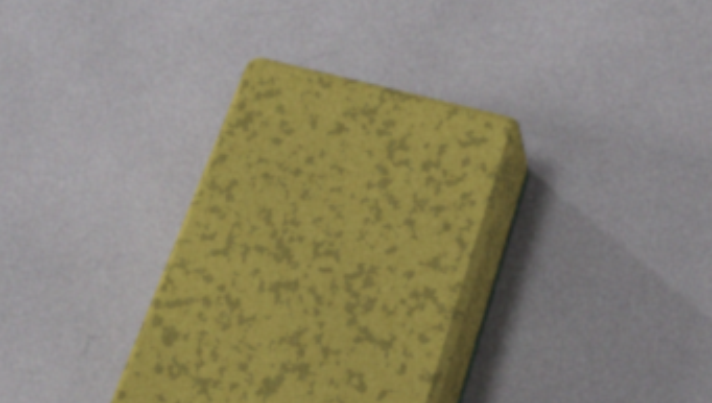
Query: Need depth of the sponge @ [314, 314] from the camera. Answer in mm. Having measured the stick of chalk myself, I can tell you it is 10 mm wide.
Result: 251 mm
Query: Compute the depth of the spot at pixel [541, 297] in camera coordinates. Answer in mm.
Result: 275 mm
